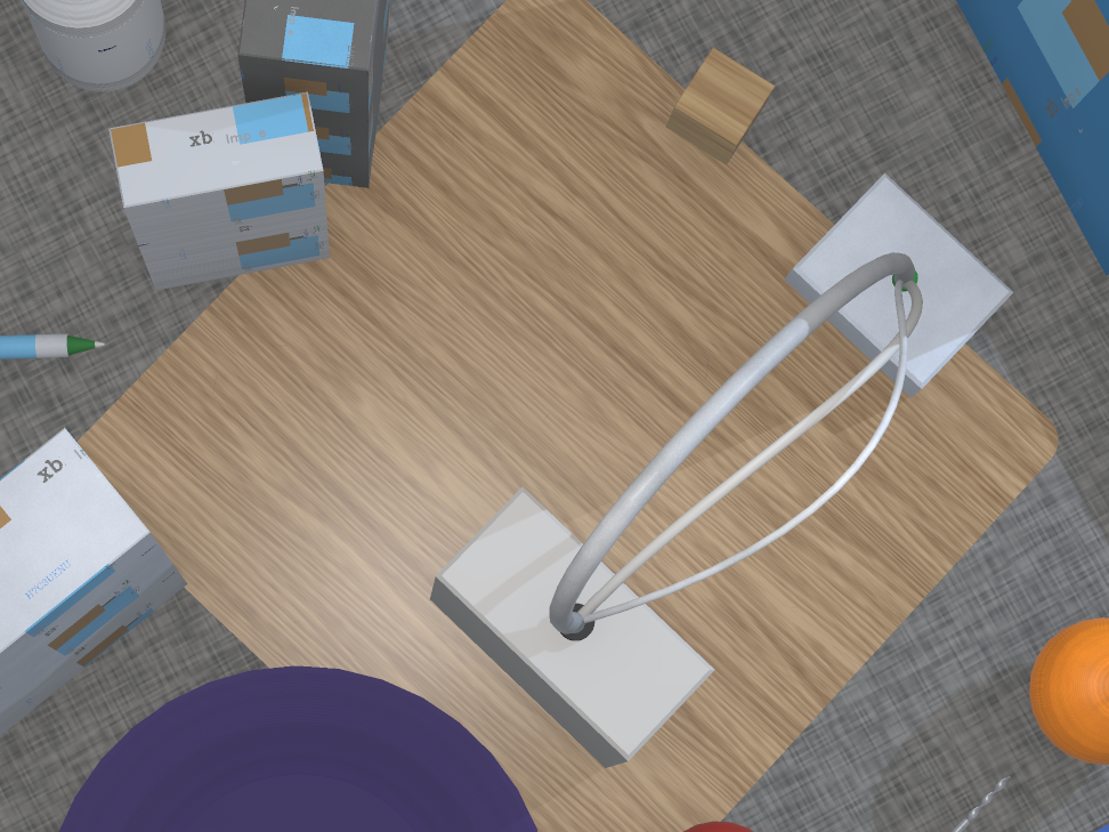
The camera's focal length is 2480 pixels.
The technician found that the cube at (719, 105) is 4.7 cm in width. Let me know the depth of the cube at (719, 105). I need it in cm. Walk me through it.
Physical size = 4.7 cm (as stated)
Endpoints: (688, 86), (751, 125)
Size in the image = sqrt((751 - 688)^2 + (125 - 86)^2) = 74 px
Distance = focal length * physical size / size in the image = 2480 * 4.7 / 74 = 157.5 cm
